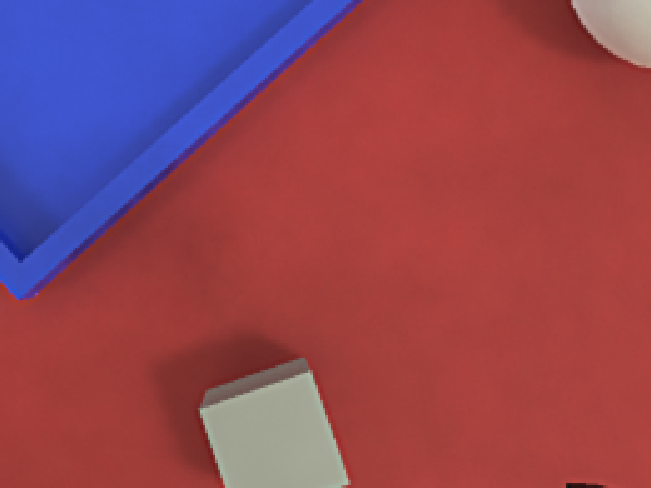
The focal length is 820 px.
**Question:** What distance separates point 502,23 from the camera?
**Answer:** Somewhere near 0.269 m.

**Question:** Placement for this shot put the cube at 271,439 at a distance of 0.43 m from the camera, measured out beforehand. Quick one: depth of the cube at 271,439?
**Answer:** That's given as 0.43 m.

